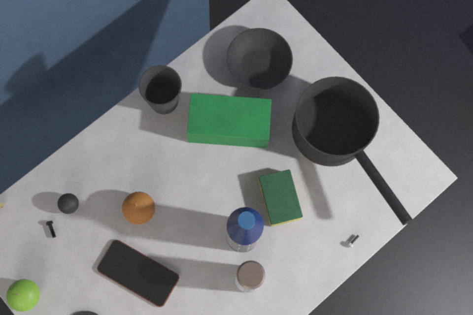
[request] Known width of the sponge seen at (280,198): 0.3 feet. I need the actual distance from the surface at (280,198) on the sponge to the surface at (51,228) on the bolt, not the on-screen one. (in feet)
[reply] 2 feet
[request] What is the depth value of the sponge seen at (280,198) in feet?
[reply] 5.6 feet
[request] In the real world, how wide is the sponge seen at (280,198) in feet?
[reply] 0.3 feet
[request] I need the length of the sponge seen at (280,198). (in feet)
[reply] 0.5 feet
